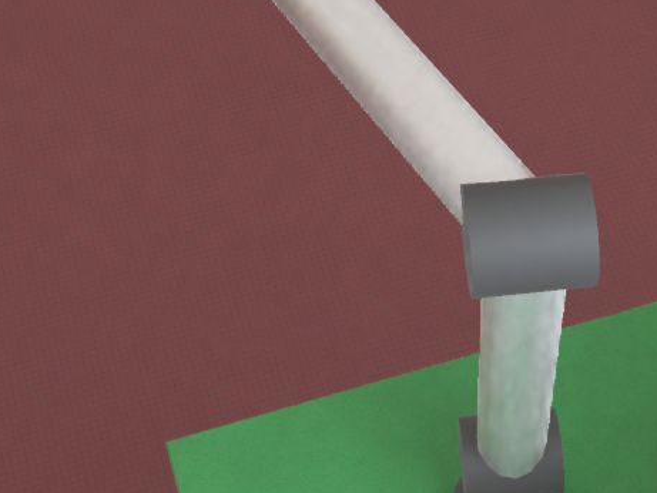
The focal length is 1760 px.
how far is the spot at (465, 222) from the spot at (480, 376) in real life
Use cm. approximately 22.7 centimetres
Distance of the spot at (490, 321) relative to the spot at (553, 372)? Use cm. approximately 11.5 centimetres
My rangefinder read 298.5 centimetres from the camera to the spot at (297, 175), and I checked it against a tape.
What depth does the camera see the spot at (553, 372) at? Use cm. approximately 133 centimetres
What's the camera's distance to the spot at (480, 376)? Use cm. approximately 134.7 centimetres
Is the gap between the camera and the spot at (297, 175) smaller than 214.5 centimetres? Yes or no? no
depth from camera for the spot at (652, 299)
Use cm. approximately 280.5 centimetres
